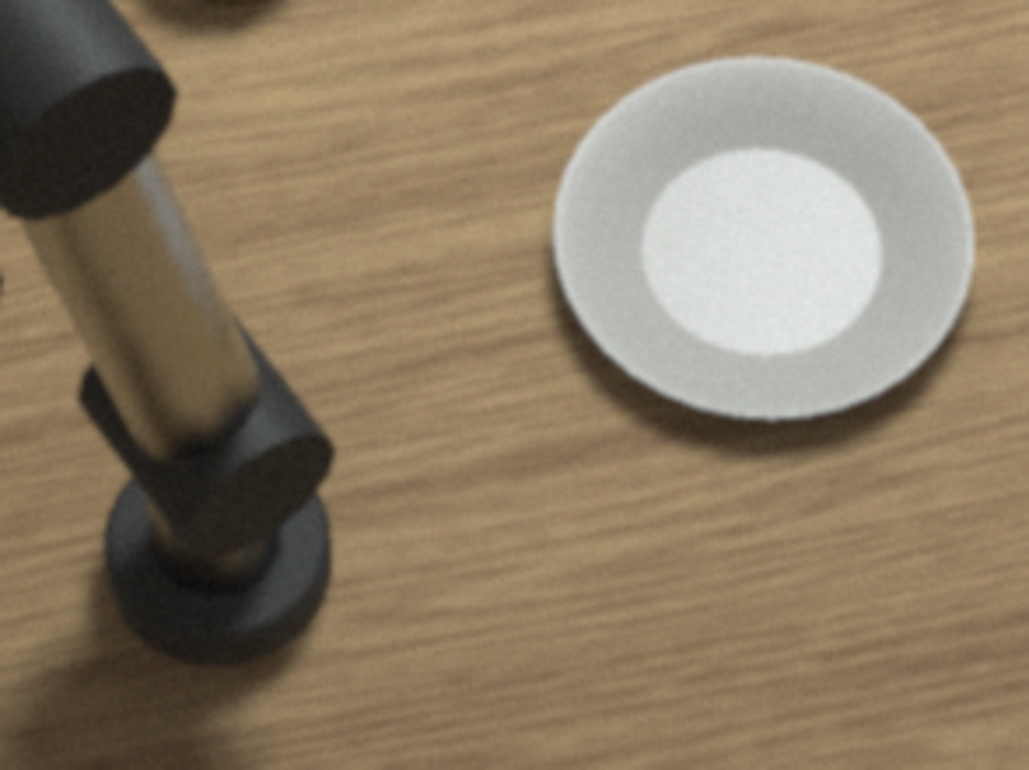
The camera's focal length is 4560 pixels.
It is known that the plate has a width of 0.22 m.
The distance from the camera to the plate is 2.45 m.
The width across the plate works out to 0.22 m.
